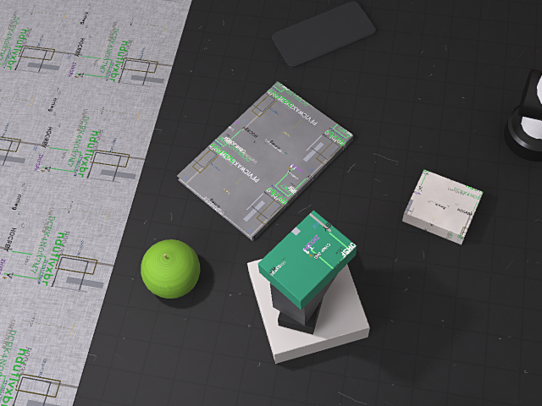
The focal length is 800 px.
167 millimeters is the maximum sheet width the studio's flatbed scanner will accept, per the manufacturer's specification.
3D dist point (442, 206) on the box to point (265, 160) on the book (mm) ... 251
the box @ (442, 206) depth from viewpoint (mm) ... 1065
